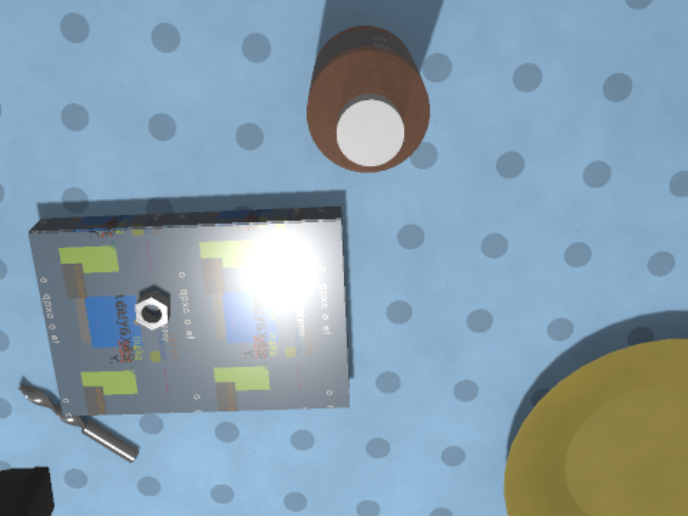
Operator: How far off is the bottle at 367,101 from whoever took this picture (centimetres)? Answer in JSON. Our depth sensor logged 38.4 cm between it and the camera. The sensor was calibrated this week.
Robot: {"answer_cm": 38.4}
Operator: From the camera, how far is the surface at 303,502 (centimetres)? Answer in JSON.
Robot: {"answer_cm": 62.8}
